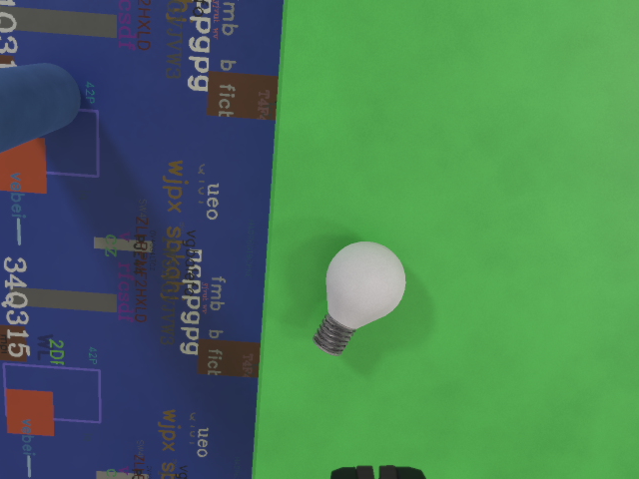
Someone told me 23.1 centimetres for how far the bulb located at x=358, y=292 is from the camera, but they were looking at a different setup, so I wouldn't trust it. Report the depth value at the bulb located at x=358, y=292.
About 31 centimetres

